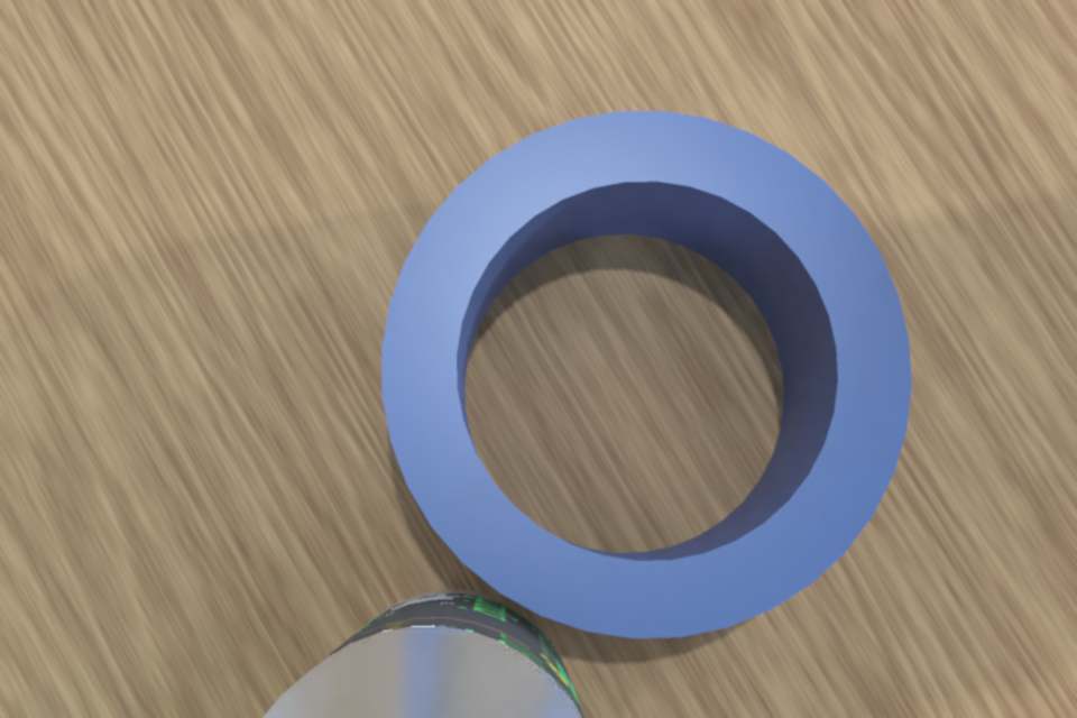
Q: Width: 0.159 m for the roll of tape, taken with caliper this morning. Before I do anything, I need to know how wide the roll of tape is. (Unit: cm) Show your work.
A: Actual span = 15.9 cm (from the question)
Answer: 15.9 cm
